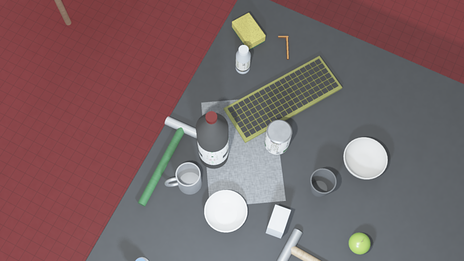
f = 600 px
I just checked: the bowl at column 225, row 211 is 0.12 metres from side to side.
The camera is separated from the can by 1.69 metres.
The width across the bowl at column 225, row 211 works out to 0.12 metres.
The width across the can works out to 0.07 metres.
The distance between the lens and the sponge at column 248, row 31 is 1.89 metres.
